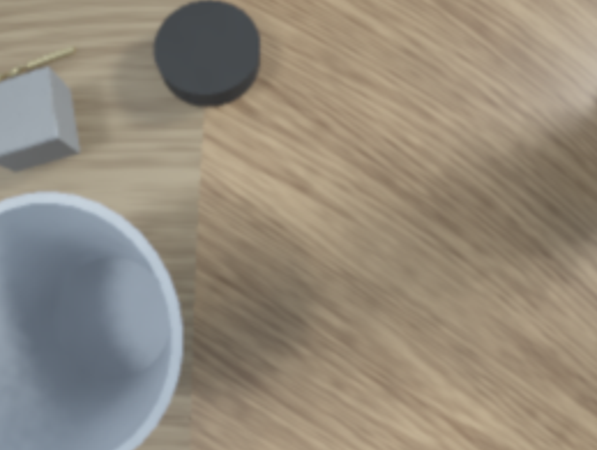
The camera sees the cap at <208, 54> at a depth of 23.8 cm.
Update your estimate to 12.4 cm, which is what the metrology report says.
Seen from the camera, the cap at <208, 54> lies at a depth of 12.4 cm.
